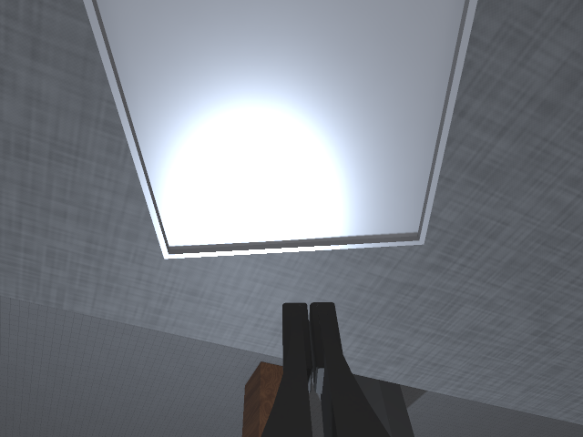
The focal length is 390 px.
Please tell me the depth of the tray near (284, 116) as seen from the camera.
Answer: roughly 30.4cm
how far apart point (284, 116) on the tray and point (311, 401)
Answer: roughly 181.9cm
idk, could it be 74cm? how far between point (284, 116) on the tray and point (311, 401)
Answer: roughly 181.9cm
